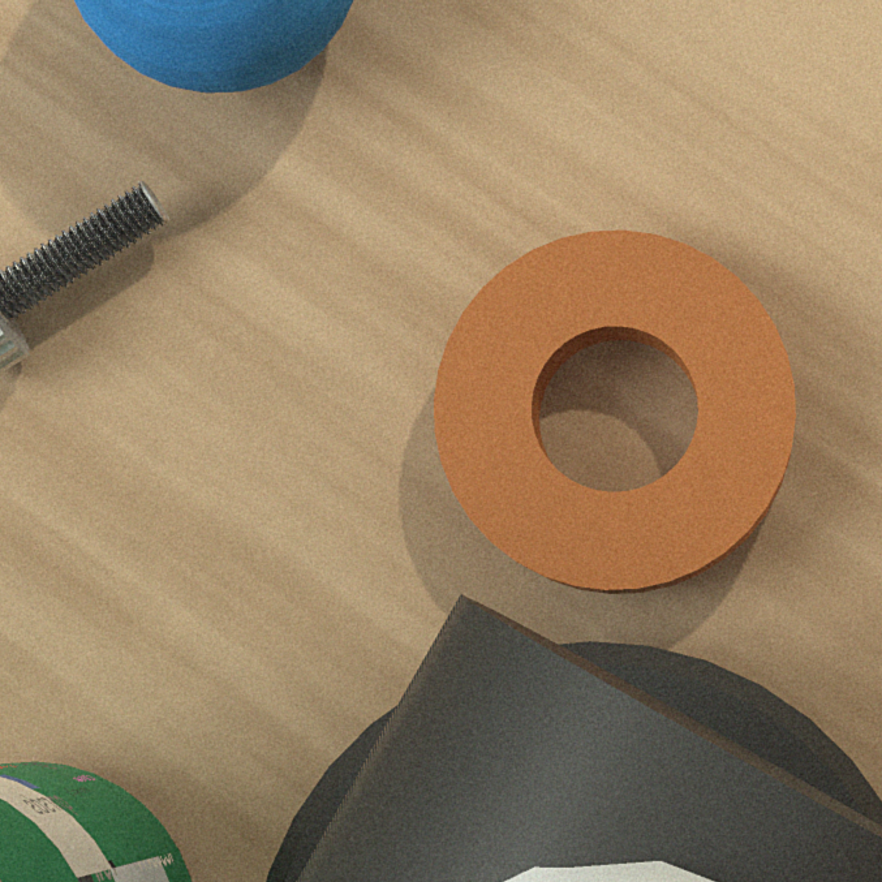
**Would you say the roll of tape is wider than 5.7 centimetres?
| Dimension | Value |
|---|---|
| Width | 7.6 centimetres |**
yes

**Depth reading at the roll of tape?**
about 53 centimetres

